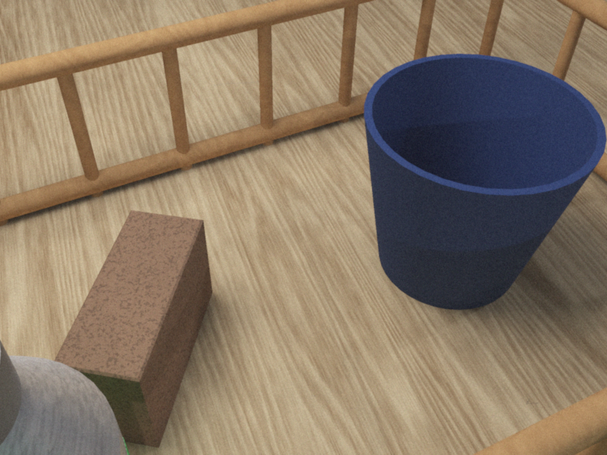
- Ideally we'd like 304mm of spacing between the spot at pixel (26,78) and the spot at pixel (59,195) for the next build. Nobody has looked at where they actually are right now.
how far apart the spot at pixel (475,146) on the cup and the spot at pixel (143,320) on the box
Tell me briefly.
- That's roughly 165mm.
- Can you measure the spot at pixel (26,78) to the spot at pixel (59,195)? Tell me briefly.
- It comes to 64mm.
